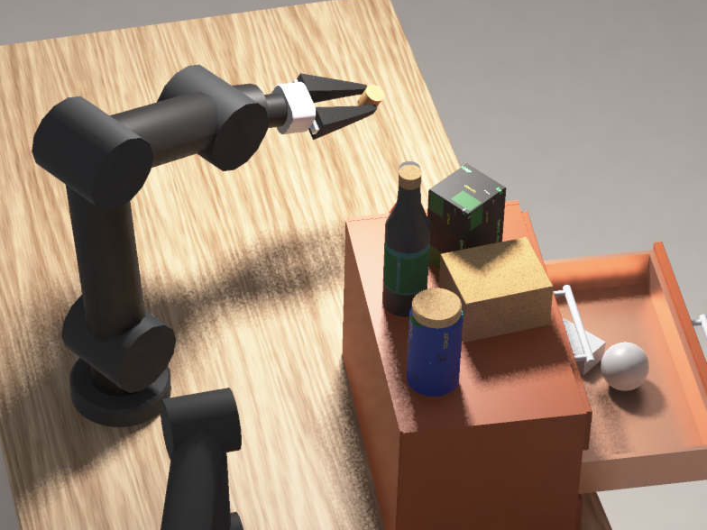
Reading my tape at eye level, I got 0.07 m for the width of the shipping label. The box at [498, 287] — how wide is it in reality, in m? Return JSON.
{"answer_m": 0.13}
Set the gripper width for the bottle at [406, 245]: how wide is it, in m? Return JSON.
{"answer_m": 0.06}
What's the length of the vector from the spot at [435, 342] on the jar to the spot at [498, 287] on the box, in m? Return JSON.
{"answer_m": 0.17}
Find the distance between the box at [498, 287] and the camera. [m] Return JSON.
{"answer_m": 4.07}
